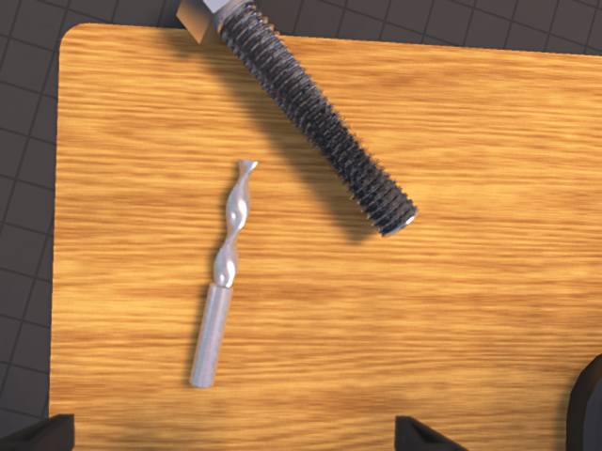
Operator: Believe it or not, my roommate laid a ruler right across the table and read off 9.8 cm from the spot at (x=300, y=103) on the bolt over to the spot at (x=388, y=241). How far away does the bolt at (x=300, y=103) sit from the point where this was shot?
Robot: 25.9 cm
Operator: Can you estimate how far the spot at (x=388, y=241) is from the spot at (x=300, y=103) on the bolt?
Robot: 9.8 cm
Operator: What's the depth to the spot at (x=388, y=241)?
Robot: 29.4 cm
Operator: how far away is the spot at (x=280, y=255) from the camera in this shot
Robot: 28.8 cm
